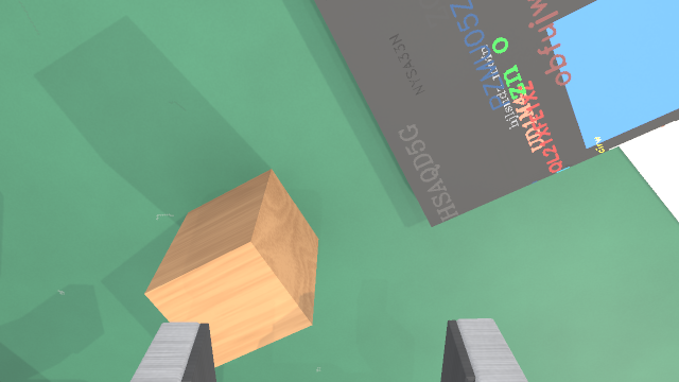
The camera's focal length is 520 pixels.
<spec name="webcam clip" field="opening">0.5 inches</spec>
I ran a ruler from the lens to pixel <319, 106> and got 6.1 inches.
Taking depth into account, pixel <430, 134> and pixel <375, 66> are 1 inch apart.
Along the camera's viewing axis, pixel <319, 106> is 6.1 inches out.
